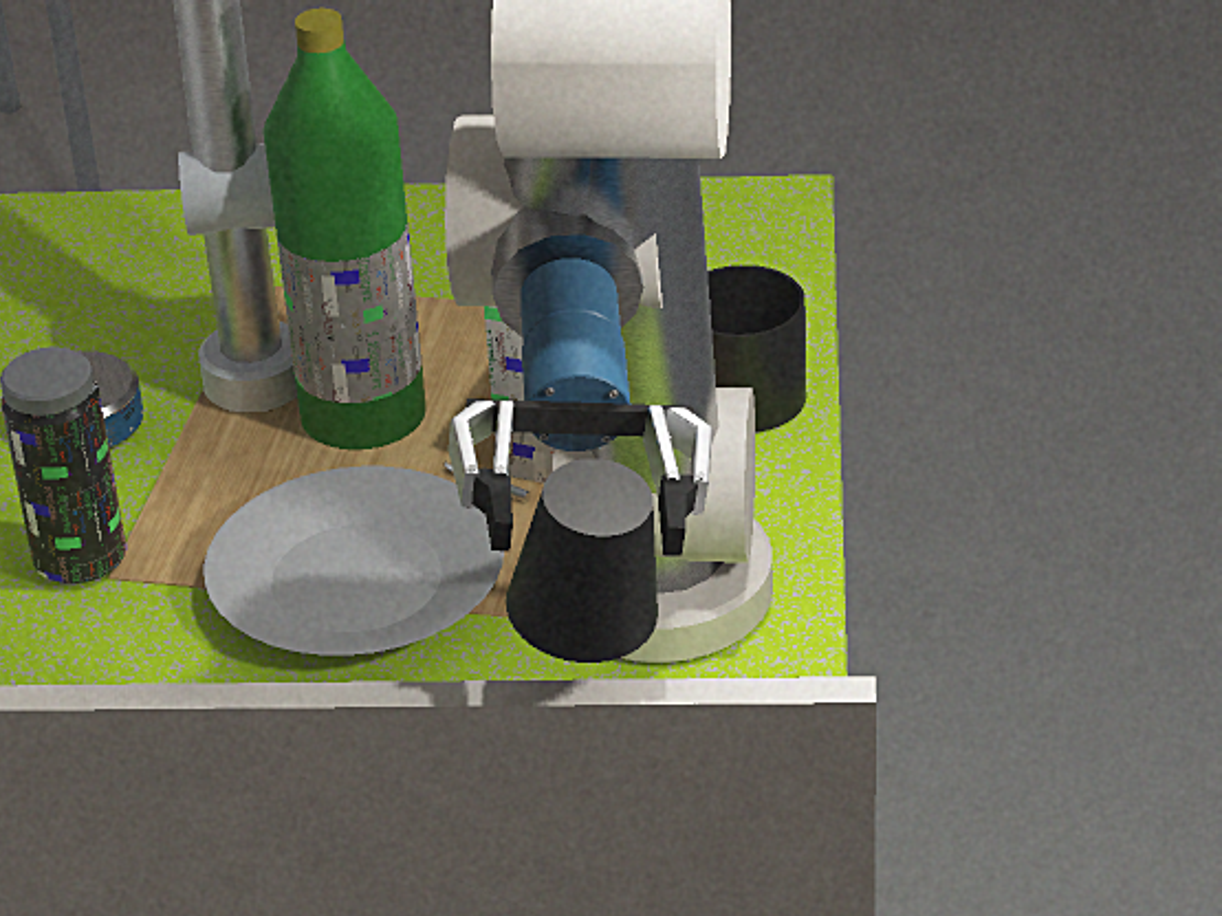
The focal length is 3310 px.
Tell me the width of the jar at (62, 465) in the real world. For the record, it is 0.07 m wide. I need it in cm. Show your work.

Physical size ≈ 7.0 cm, as given
There's nothing to calculate: the width is 7.0 cm.
